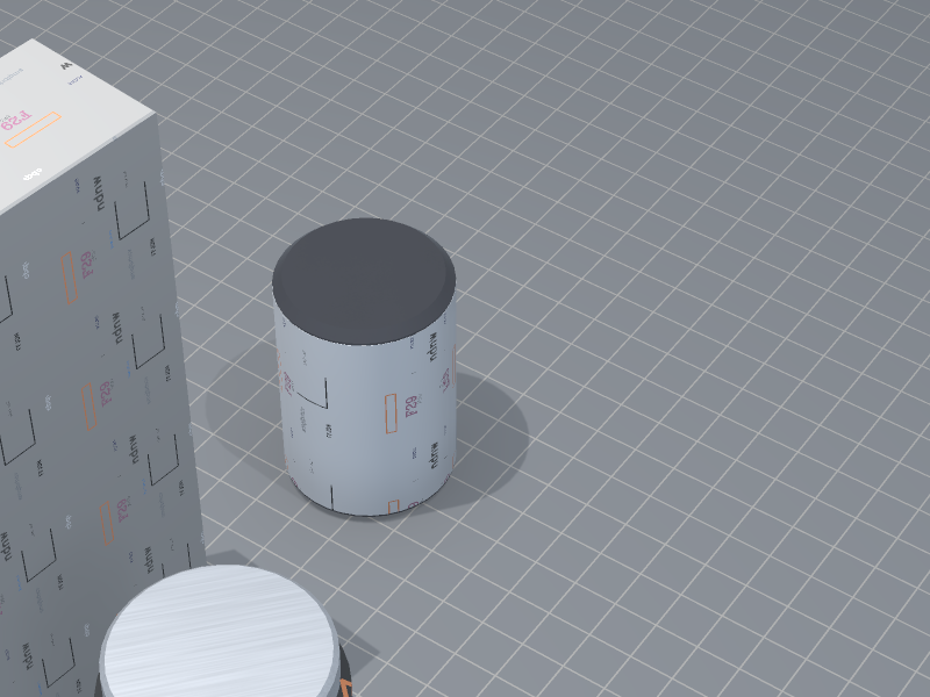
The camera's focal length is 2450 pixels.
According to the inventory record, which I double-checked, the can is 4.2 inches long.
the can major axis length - 4.2 inches
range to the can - 32.2 inches
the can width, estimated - 2.4 inches
